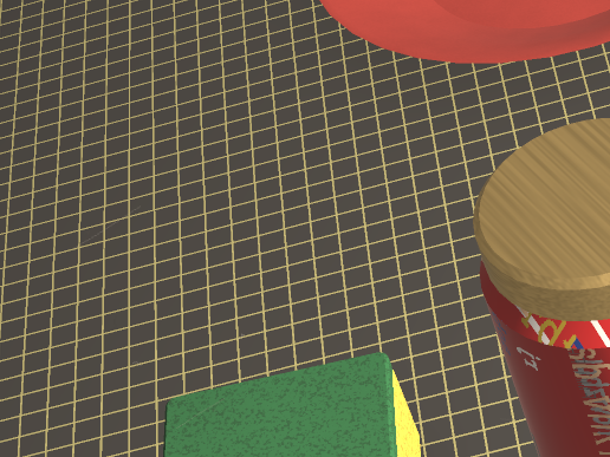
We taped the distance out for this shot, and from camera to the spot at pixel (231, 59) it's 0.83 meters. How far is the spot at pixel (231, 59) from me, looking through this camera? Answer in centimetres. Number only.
83
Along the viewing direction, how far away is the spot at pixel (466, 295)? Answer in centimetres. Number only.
69.6
